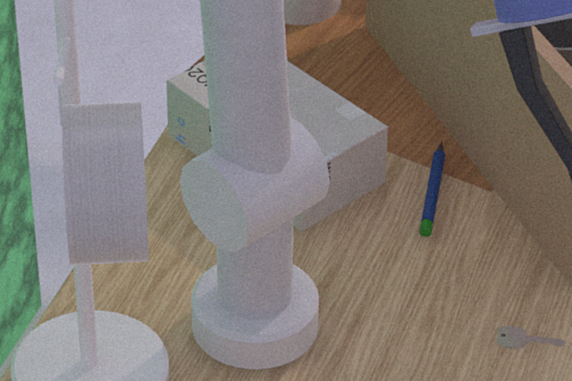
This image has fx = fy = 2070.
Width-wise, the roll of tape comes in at 5 cm.
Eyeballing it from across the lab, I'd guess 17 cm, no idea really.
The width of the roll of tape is 5 cm.
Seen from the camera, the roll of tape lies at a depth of 122 cm.
